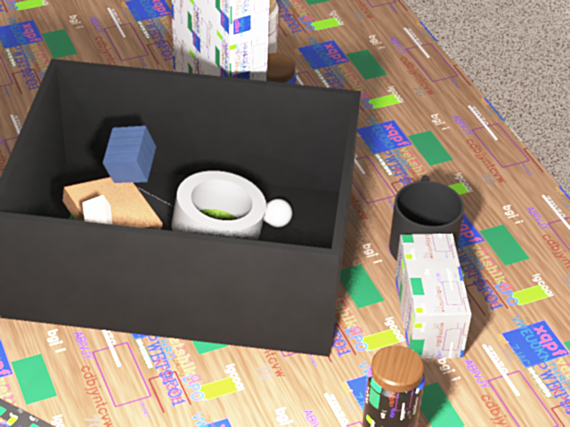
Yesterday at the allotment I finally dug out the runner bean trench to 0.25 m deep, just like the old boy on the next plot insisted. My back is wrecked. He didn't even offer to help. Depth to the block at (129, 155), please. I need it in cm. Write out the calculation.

Physical span ≈ 6.3 cm
Endpoints: (105, 155), (154, 153)
Apparent span = sqrt((154 - 105)^2 + (155 - 153)^2) = 49 px
Focal length ≈ 1330 px
Distance = focal length * physical span / apparent span = 1330 * 6.3 / 49 = 171.0 cm
